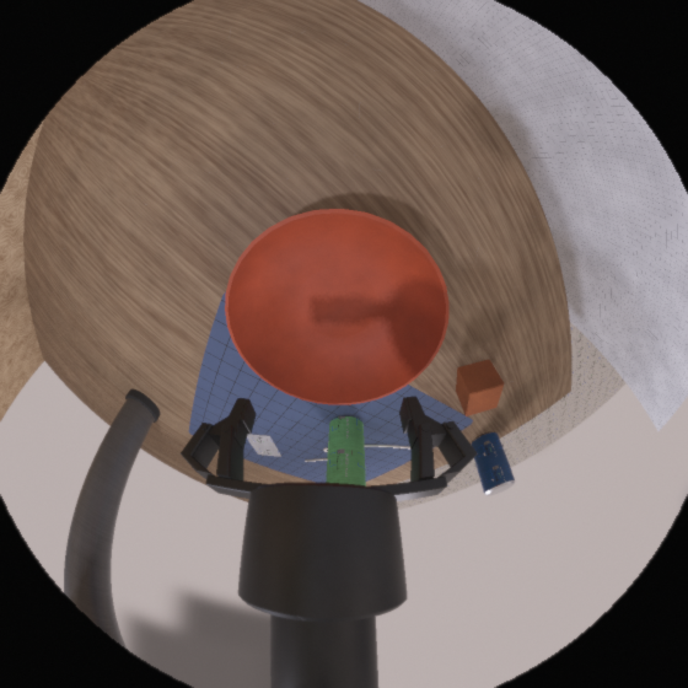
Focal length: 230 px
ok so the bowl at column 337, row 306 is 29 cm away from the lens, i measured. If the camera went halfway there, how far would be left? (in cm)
14.5 cm.

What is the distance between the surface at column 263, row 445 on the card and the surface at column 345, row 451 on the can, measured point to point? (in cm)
26.9 cm.

